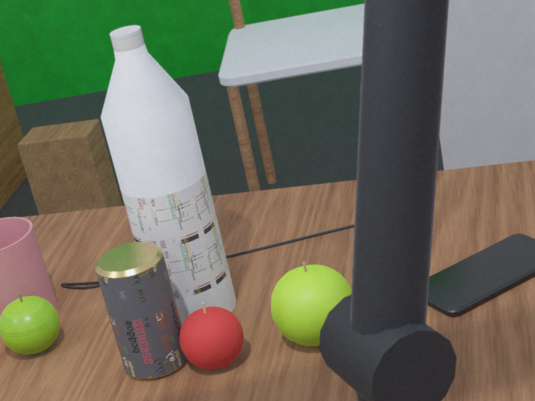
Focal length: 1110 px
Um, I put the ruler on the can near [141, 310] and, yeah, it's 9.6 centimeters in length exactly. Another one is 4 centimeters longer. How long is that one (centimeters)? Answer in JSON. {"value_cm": 13.6}
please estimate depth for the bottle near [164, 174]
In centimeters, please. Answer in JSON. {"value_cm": 77.4}
